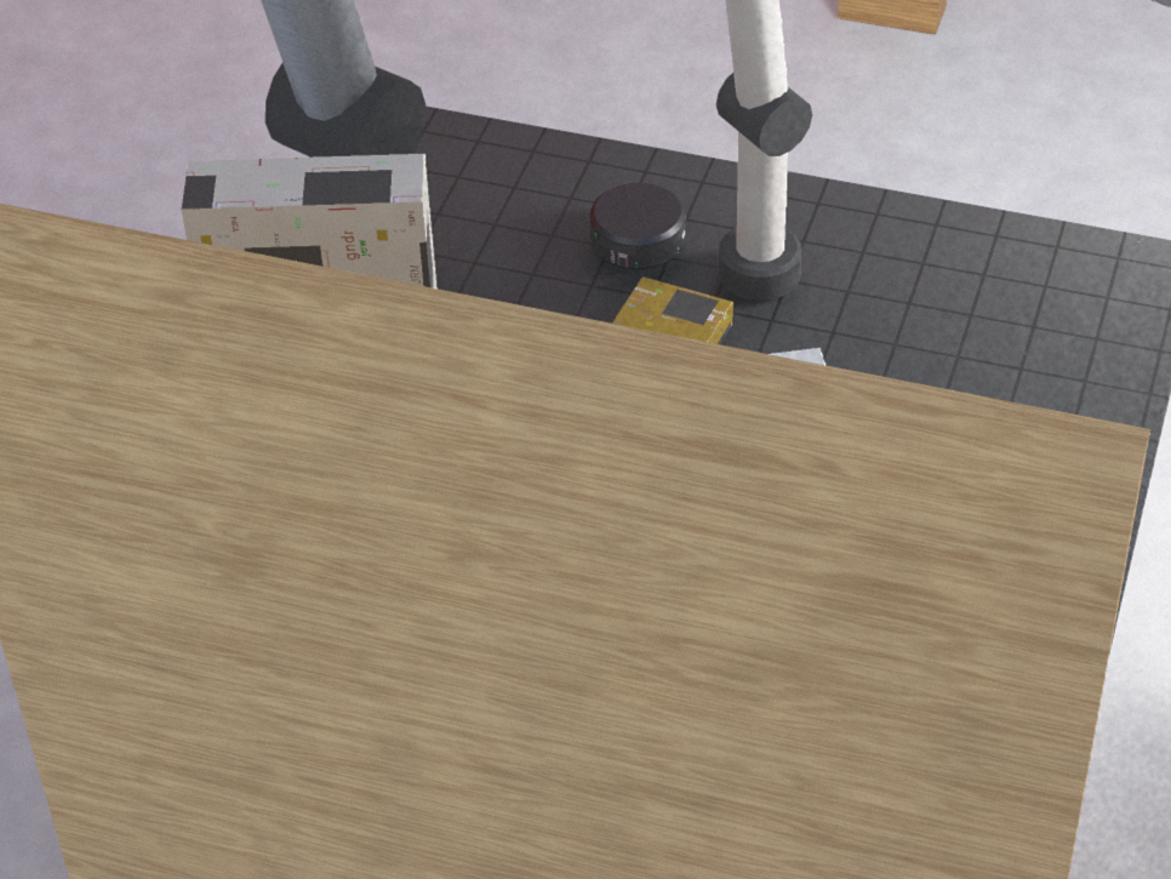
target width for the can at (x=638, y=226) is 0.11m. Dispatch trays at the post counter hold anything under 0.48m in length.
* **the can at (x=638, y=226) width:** 0.08m
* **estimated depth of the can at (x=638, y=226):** 2.28m
